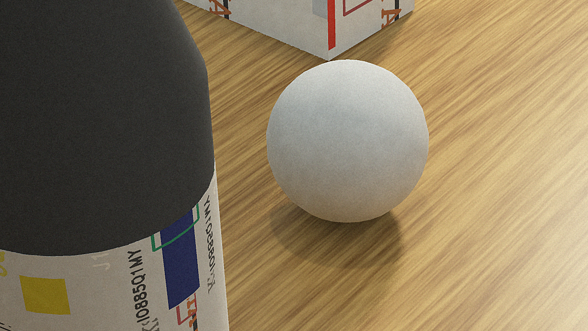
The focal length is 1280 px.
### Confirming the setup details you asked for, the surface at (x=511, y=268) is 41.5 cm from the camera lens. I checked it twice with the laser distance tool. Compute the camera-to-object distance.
41.5 cm.

